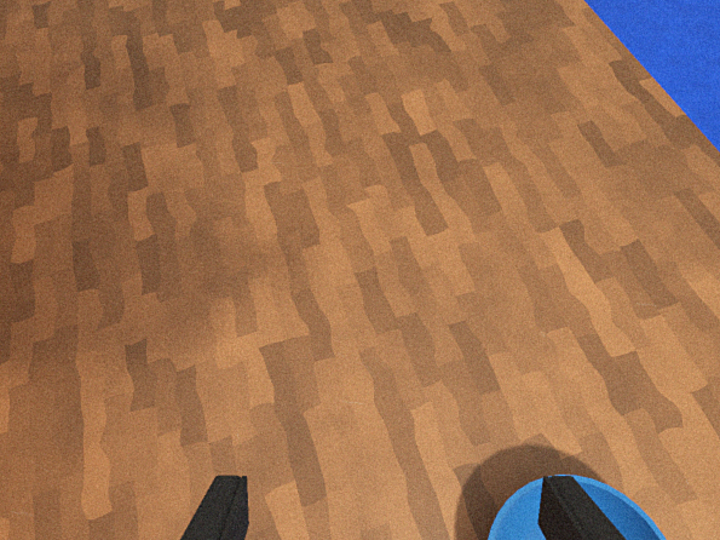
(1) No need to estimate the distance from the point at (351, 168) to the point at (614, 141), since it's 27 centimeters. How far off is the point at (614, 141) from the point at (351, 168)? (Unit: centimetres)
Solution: 27
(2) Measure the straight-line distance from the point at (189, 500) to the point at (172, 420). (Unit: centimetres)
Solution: 6.3
